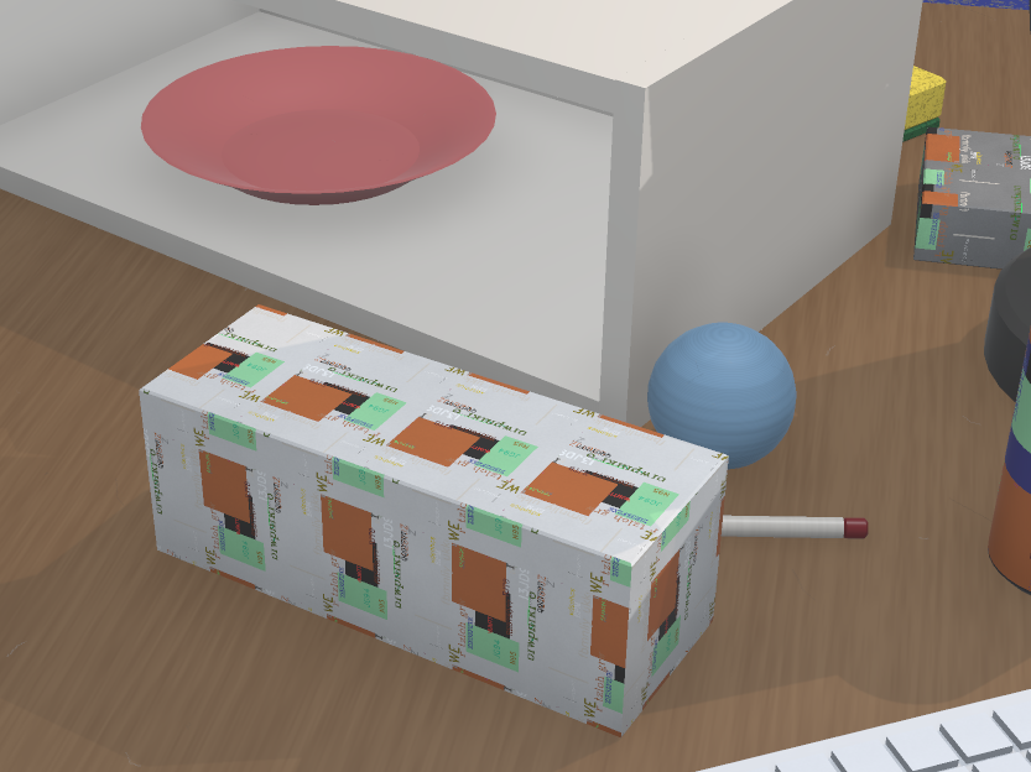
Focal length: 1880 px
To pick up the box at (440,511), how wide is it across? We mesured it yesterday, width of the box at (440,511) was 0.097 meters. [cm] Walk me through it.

Physical span = 9.7 cm (given)
There's nothing to calculate: the width is 9.7 cm.
